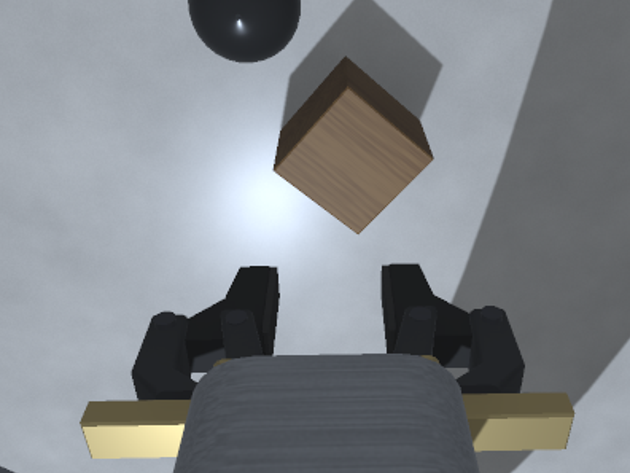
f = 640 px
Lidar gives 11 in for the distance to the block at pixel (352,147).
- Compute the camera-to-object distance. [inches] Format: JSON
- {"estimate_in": 11}
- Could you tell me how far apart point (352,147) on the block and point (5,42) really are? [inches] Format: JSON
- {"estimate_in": 6.9}
